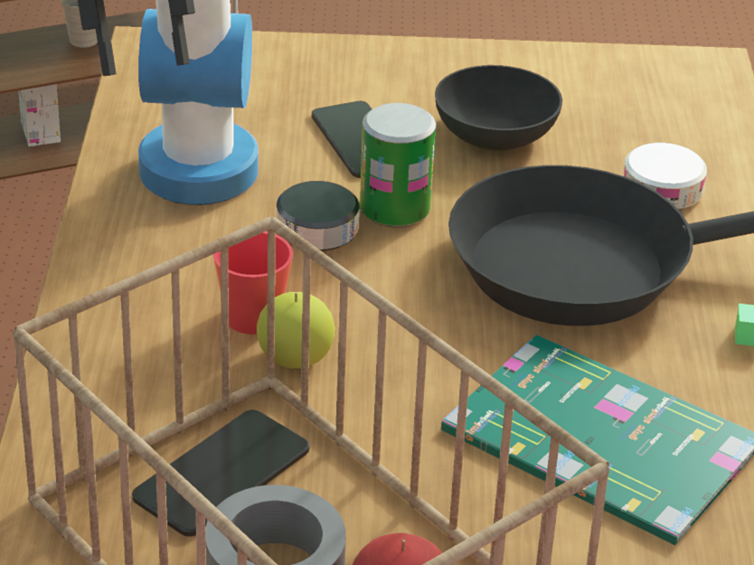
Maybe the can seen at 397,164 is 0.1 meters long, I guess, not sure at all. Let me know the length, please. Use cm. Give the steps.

Distance ~ 195.1 cm
Endpoints: (393, 226), (400, 103)
Span in the image = sqrt((400 - 393)**2 + (226 - 103)**2) = 123 px
Focal length ~ 1900 px
Physical span = distance * span in the image / focal length = 195.1 * 123 / 1900 = 12.6 cm
